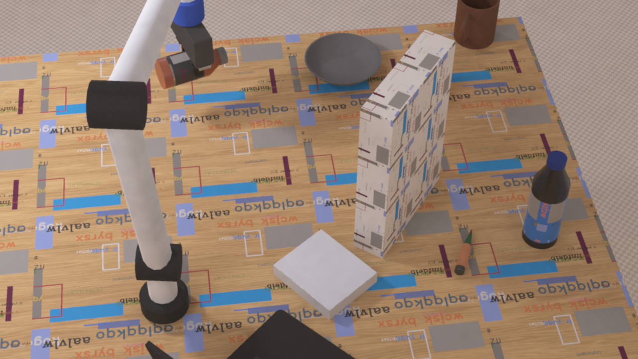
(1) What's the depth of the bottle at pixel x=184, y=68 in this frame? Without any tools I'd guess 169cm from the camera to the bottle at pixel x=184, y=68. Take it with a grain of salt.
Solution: 200cm
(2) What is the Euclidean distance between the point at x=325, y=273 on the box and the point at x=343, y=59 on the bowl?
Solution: 53cm
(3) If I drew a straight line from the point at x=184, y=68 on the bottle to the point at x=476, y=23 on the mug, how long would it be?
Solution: 57cm
